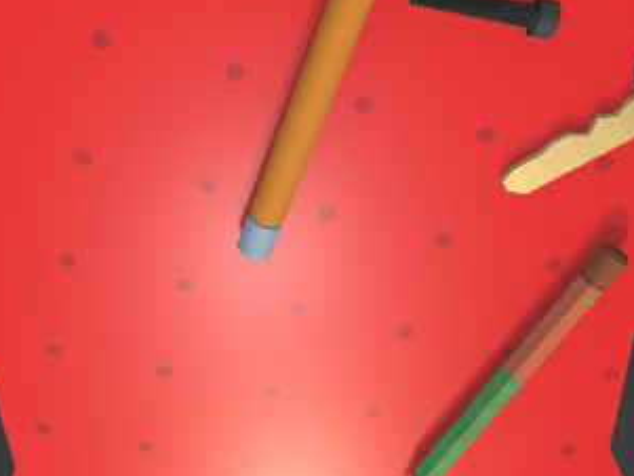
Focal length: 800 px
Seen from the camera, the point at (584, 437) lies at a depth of 22 cm.
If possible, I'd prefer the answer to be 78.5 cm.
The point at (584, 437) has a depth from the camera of 22 cm.
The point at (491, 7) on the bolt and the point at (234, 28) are 5 cm apart.
